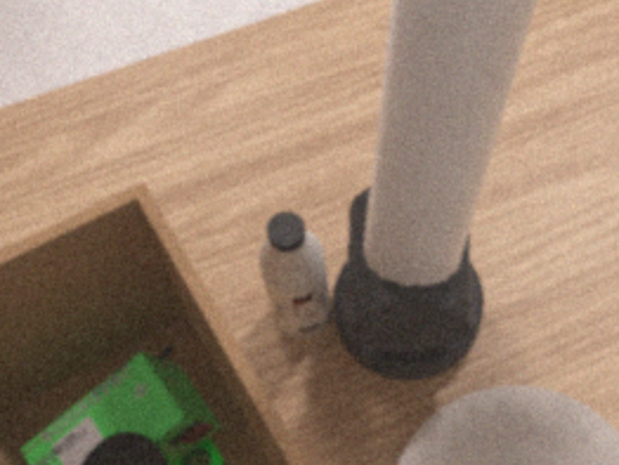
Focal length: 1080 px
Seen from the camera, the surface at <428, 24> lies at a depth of 56.5 cm.
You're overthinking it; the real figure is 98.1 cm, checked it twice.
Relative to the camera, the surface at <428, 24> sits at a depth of 98.1 cm.
